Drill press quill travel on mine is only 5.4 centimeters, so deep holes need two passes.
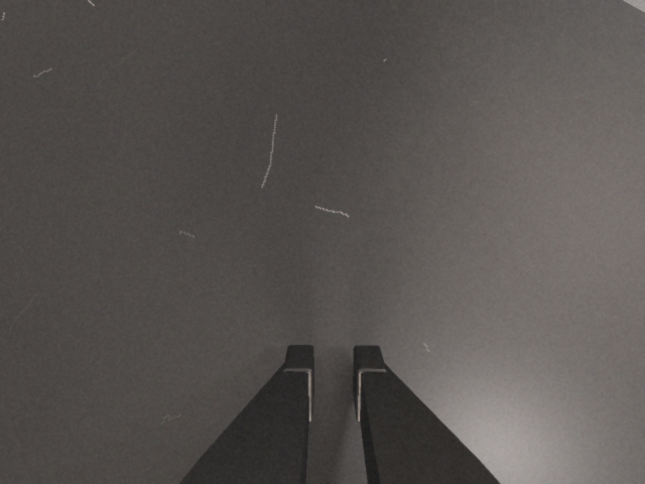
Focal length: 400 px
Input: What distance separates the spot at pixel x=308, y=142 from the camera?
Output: 16.6 centimeters
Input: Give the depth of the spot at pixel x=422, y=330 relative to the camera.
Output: 13.7 centimeters
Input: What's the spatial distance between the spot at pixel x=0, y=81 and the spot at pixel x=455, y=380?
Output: 21.9 centimeters
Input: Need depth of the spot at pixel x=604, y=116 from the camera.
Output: 18 centimeters
